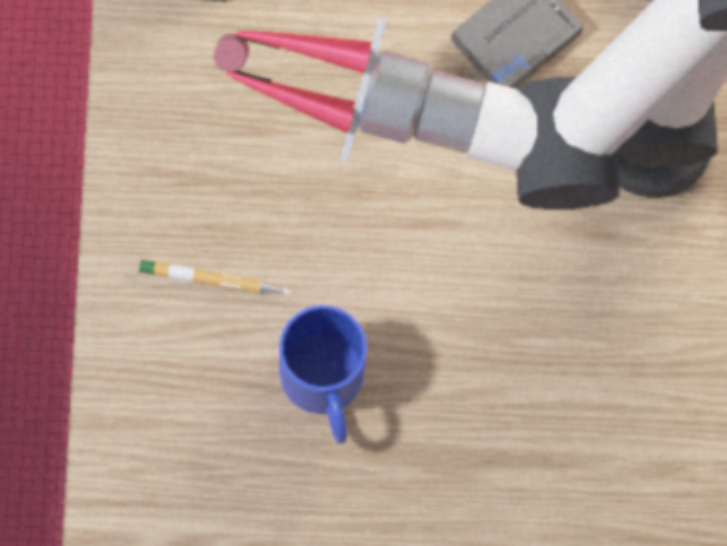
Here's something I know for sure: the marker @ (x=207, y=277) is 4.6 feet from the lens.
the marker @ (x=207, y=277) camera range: 4.6 feet
